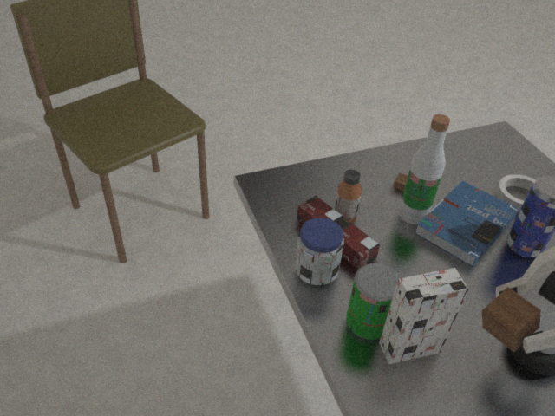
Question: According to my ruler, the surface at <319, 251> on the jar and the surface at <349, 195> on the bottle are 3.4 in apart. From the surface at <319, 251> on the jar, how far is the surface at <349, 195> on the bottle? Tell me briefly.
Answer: Using the given value, 3.4 in.

